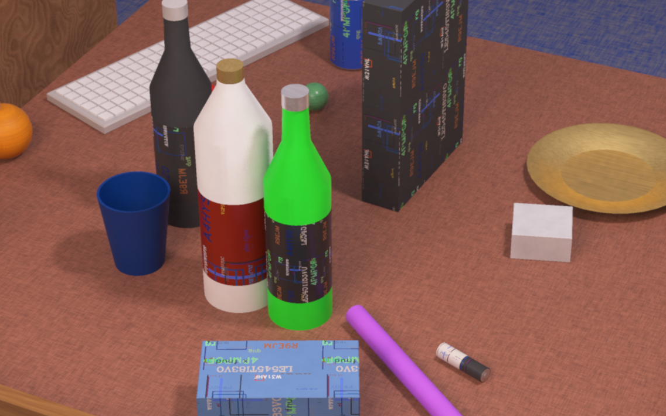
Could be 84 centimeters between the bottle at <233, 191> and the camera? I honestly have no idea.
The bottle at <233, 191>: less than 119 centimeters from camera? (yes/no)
no
